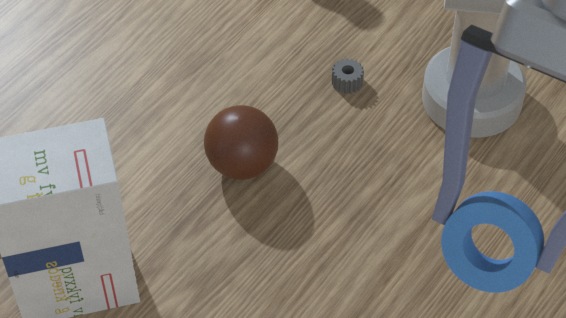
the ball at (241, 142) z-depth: 105 cm
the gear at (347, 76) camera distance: 115 cm
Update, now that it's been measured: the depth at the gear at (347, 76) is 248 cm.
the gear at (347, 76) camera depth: 248 cm
